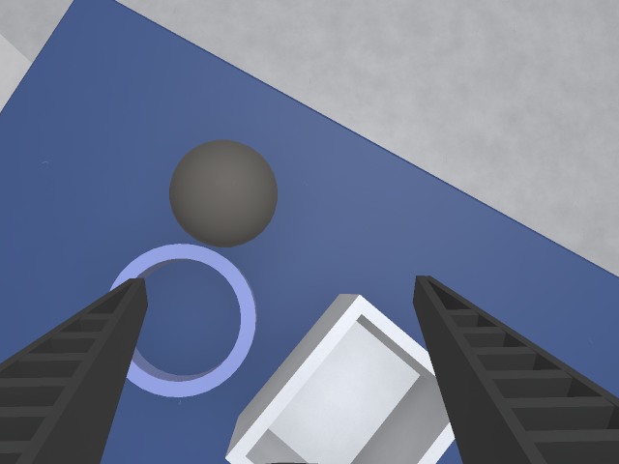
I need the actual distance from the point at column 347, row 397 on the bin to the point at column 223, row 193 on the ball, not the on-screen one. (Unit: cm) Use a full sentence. The Euclidean distance from the point at column 347, row 397 on the bin to the point at column 223, row 193 on the ball measures 15.9 centimetres.
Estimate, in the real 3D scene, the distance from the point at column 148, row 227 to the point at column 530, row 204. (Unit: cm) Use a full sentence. As the crow flies, the point at column 148, row 227 to the point at column 530, row 204 is 117.7 centimetres.
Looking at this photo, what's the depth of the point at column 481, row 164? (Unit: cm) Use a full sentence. Relative to the camera, the point at column 481, row 164 sits at a depth of 133.6 centimetres.
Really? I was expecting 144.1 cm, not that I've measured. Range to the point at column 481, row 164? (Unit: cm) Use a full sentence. Relative to the camera, the point at column 481, row 164 sits at a depth of 133.6 centimetres.
